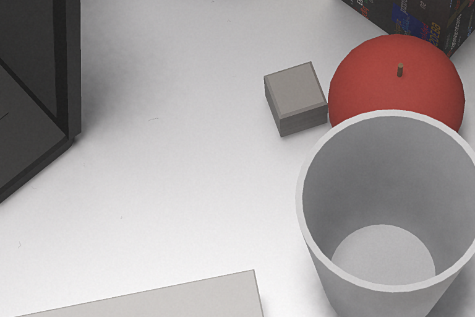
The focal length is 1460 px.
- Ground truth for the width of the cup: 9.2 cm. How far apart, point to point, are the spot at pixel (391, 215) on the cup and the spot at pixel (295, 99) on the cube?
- 8.4 cm.
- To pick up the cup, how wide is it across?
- 9.2 cm.
